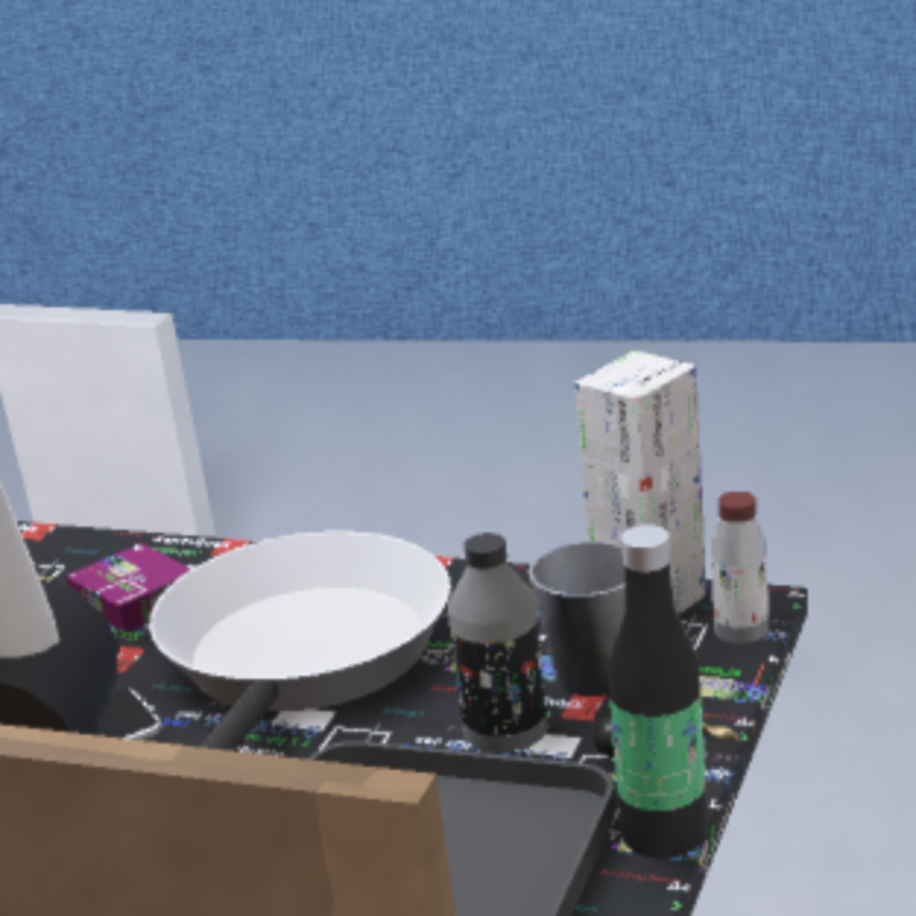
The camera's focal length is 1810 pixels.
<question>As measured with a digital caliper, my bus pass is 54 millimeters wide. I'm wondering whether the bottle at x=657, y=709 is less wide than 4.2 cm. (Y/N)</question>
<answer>N</answer>
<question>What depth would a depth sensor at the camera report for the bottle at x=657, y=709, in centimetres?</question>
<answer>117.1 cm</answer>
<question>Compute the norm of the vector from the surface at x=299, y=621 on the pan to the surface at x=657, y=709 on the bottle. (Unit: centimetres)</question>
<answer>47.1 cm</answer>
